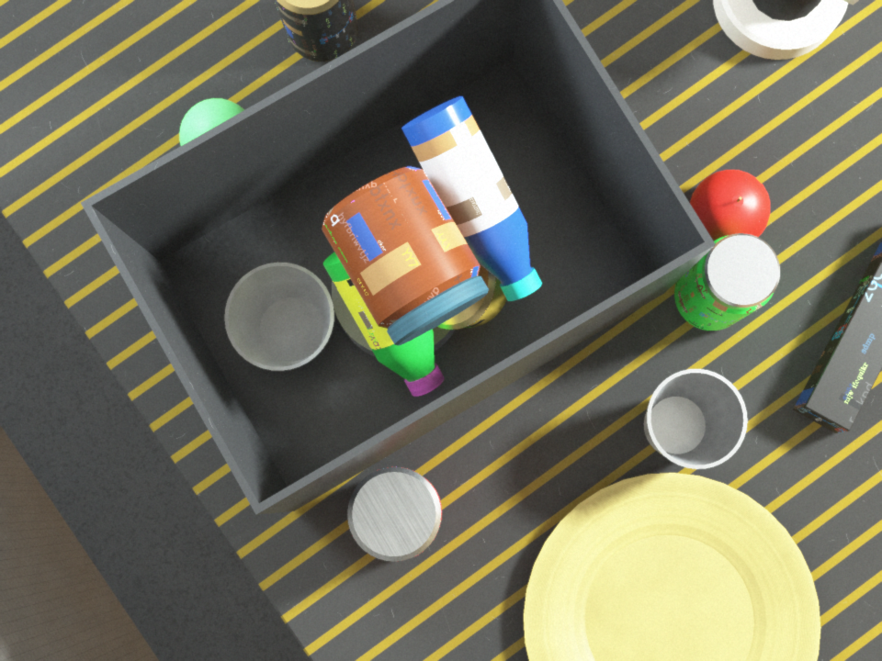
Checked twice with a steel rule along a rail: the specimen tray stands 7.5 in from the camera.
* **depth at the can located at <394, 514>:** 39.1 in
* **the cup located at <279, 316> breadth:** 3.6 in
